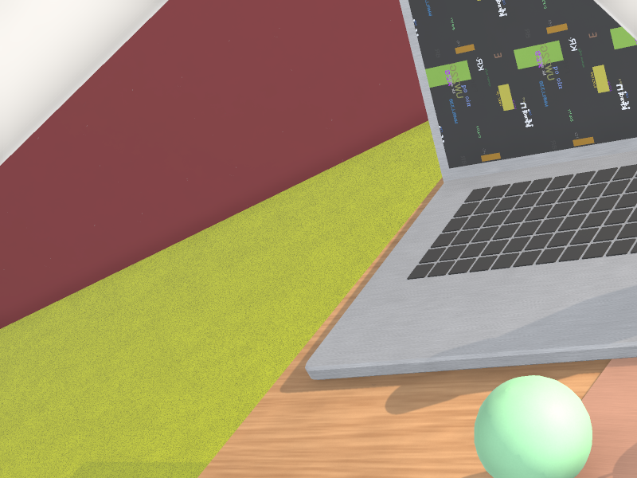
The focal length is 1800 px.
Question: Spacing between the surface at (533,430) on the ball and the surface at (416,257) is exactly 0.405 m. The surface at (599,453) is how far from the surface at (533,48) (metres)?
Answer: 0.453 m

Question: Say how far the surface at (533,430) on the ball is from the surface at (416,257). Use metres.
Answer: 0.405 m

